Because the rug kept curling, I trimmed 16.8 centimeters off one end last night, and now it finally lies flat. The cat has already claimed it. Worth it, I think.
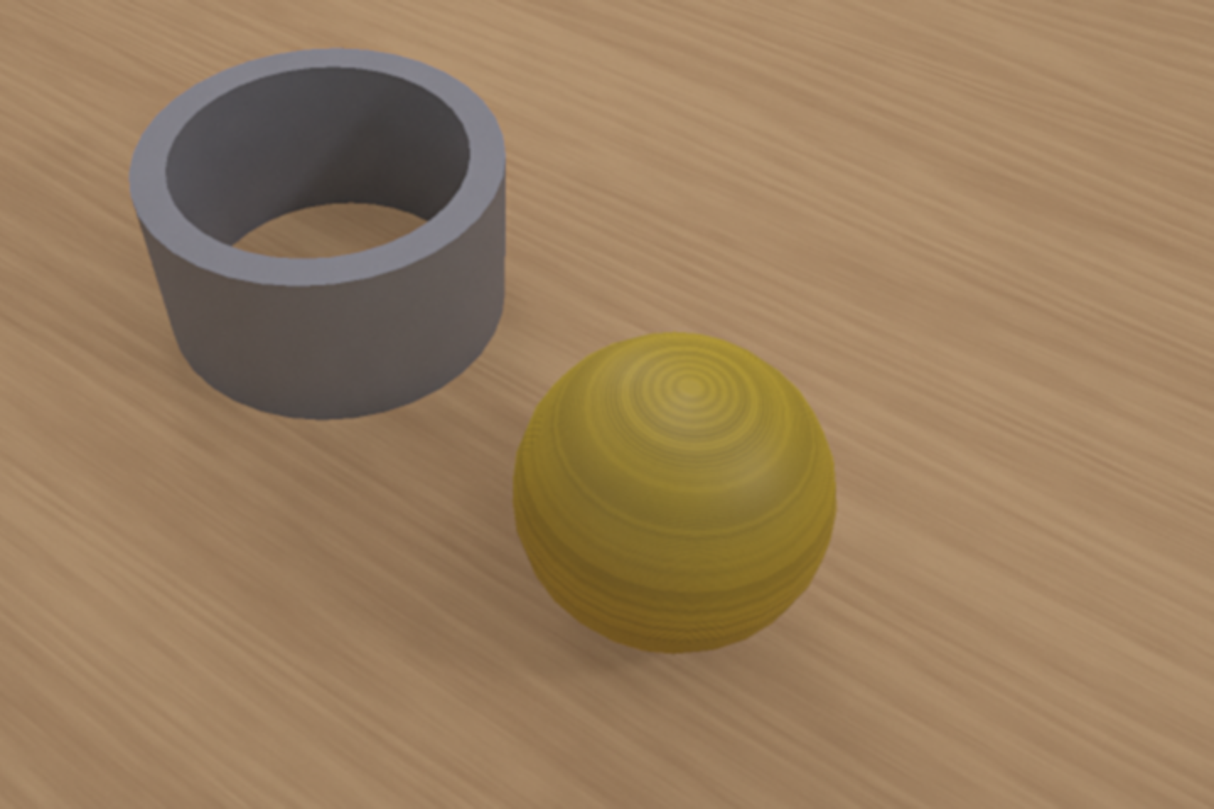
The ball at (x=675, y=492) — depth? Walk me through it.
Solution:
Actual size ≈ 6.3 cm
Opposite edges: (513, 492), (835, 492)
Apparent size = 835 − 513 = 322 px
Focal length ≈ 1180 px
Distance from the camera = focal length × actual size / apparent size = 1180 × 6.3 / 322 = 23.1 cm
